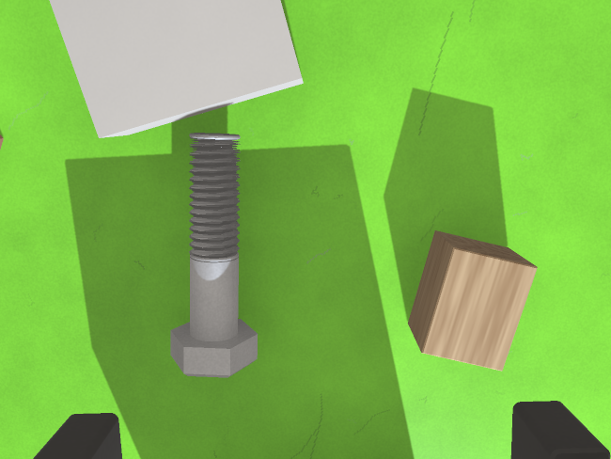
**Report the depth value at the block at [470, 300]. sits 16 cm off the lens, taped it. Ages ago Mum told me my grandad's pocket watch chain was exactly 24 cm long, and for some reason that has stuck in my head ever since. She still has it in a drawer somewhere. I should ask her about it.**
16 cm

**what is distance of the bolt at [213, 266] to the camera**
About 16.4 cm

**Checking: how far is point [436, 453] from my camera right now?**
About 19.8 cm

